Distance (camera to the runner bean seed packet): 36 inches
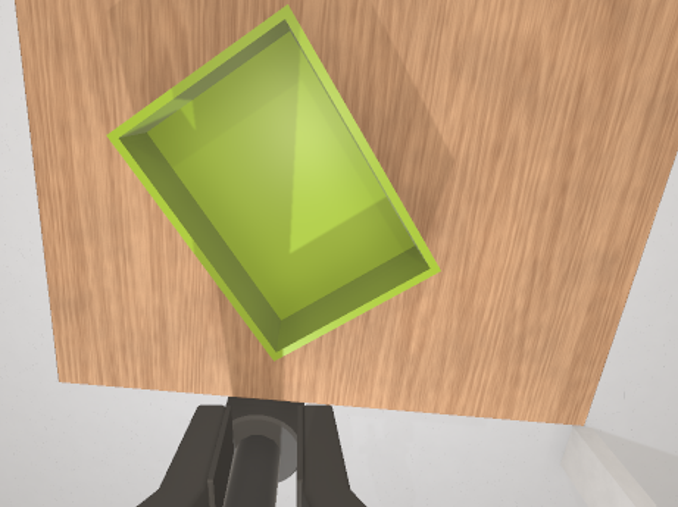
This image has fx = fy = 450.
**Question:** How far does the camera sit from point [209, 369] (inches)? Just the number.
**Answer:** 17.3

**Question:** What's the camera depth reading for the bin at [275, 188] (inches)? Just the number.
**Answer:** 15

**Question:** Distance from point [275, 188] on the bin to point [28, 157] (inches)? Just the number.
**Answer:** 47.1

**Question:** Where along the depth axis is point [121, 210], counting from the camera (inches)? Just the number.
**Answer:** 15.1

